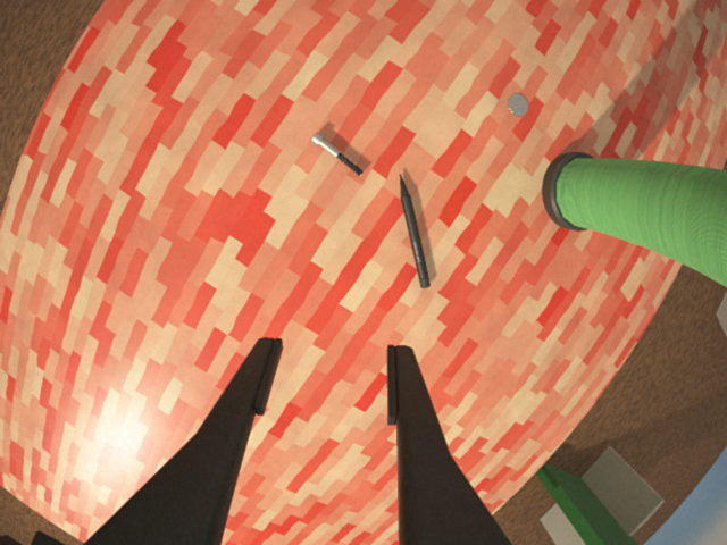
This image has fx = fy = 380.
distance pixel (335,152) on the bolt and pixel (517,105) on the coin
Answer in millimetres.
201 millimeters.
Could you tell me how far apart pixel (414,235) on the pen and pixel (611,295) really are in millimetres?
296 millimeters.
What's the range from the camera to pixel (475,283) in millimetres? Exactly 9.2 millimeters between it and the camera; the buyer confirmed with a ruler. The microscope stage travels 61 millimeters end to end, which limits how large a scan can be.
I think there's been a mix-up: it looks like 394 millimeters, not 9.2 millimeters.
